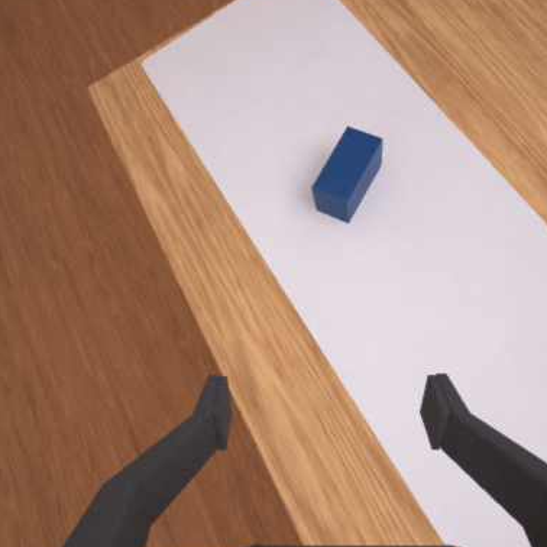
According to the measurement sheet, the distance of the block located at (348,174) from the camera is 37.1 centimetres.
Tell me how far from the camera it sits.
37.1 centimetres
